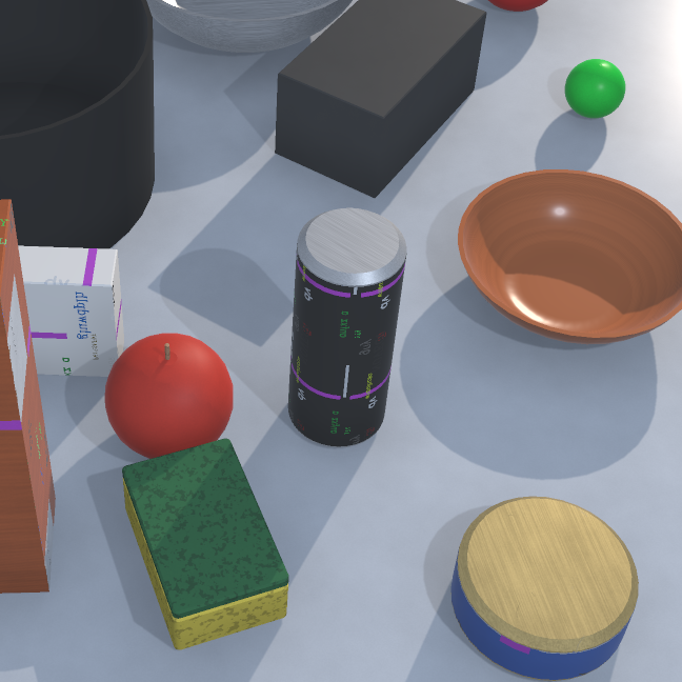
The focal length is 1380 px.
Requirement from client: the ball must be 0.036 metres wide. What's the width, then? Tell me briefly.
My estimate is 0.039 metres.
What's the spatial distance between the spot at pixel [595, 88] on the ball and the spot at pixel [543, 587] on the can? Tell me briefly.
It's about 0.389 metres.
